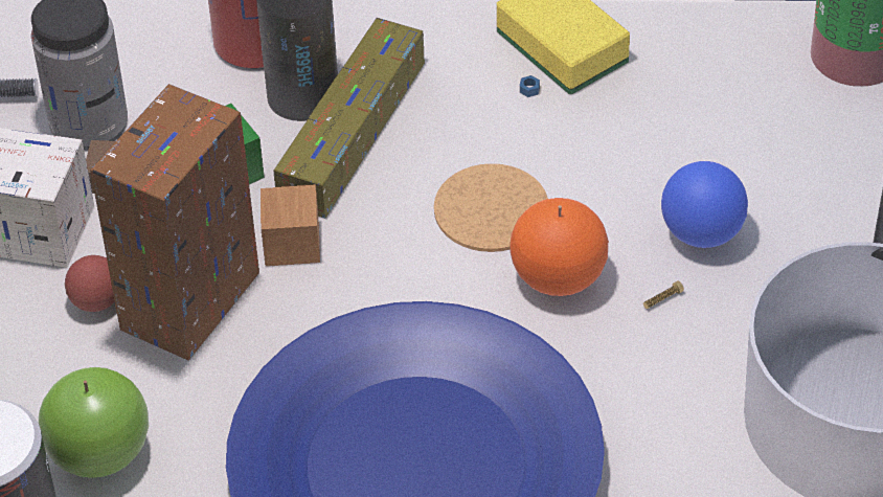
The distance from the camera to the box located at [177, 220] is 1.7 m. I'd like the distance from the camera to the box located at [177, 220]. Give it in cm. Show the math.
Depth ≈ 170.0 cm (your figure)
Answer: 170.0 cm
